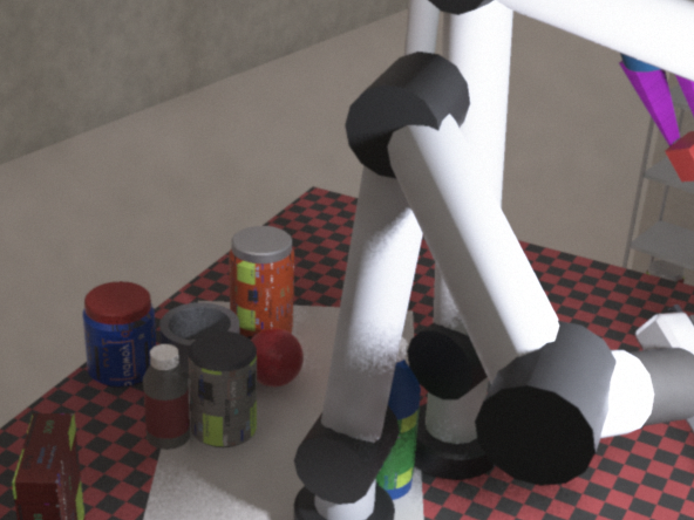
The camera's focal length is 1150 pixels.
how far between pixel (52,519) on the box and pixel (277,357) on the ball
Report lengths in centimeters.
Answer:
About 41.2 cm
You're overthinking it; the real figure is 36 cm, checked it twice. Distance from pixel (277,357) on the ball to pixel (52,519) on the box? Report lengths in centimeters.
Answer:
36 cm
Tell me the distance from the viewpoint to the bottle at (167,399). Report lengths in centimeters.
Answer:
About 105.5 cm
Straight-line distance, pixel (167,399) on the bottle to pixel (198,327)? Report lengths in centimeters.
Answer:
About 19.6 cm
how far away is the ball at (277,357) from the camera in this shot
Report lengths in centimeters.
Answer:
About 114.4 cm
